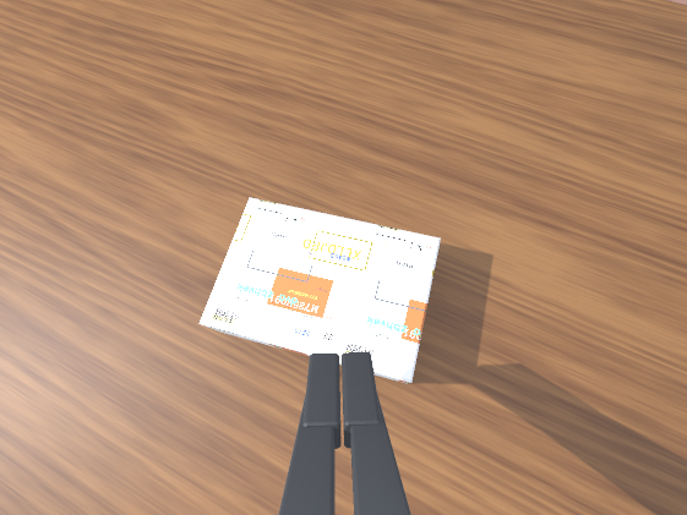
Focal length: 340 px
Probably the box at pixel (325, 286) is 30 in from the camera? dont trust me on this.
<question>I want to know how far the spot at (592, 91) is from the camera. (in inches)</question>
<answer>approximately 7.3 in</answer>
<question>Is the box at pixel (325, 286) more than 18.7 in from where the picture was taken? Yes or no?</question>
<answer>no</answer>
